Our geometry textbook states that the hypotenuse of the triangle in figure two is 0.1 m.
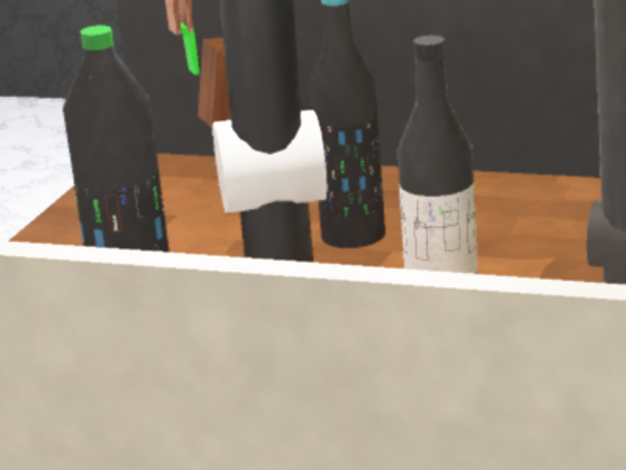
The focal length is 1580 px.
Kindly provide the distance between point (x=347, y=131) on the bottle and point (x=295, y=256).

roughly 0.23 m

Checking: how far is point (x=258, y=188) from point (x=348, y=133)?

roughly 0.25 m

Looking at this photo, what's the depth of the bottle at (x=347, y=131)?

roughly 1.77 m

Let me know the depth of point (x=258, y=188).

roughly 1.54 m

